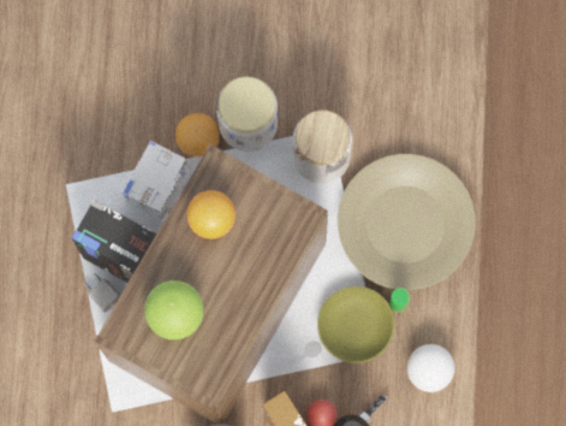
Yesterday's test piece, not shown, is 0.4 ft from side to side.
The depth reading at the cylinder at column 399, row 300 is 10.5 ft.
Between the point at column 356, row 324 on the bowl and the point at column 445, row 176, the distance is 0.8 ft.
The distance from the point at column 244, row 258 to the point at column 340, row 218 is 0.9 ft.
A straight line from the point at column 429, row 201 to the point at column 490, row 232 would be 2.6 ft long.
